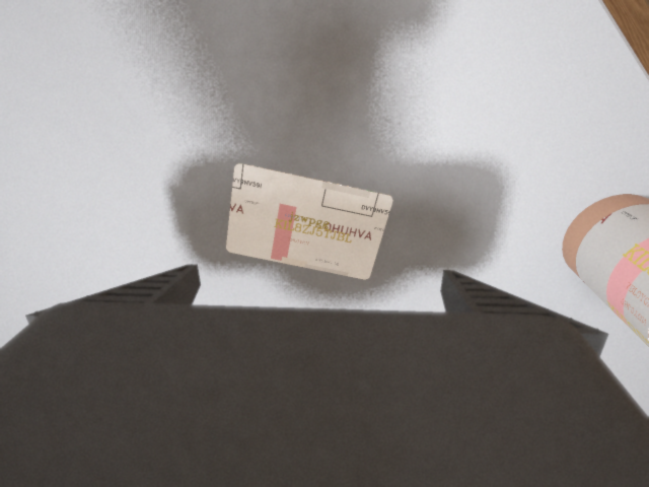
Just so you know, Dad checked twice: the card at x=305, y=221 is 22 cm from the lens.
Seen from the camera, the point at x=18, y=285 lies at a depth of 25 cm.
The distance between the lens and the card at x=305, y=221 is 22 cm.
